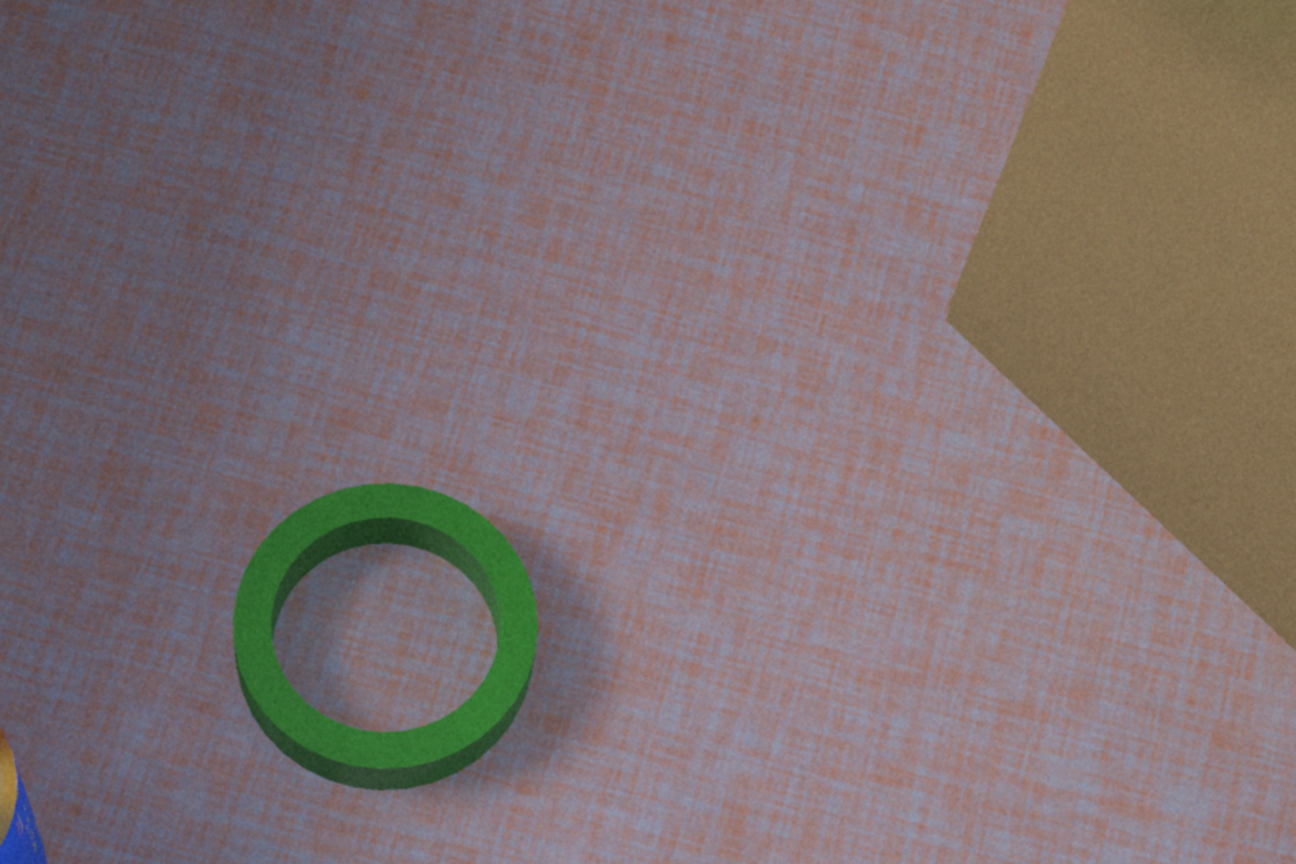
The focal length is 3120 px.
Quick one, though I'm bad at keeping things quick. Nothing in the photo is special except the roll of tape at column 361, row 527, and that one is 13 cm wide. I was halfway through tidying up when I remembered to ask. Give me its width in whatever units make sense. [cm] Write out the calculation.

Actual span ≈ 13.0 cm, as given
No estimate is needed, so the answer is 13.0 cm.
